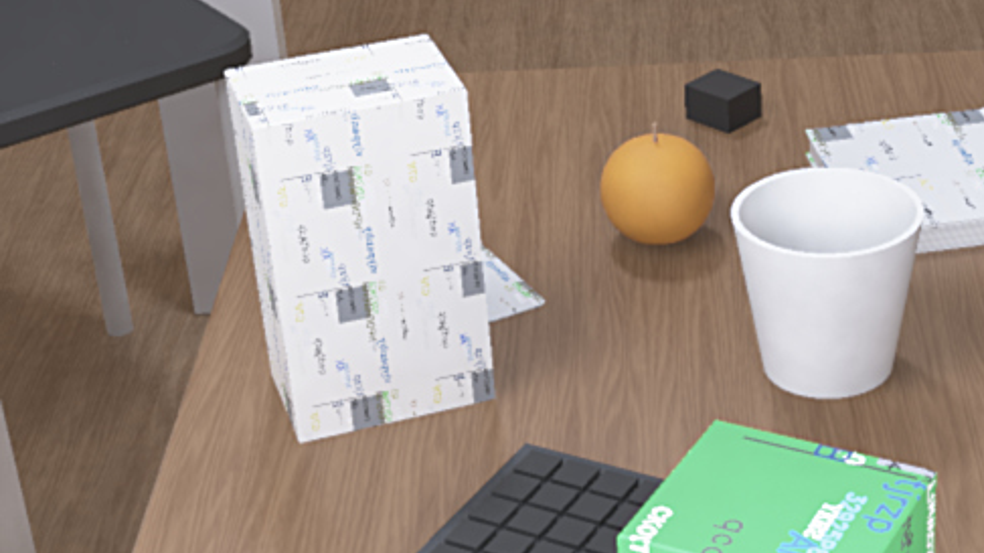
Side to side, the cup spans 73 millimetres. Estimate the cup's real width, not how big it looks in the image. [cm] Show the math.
True size ≈ 7.3 cm (your figure)
So the width is 7.3 cm.
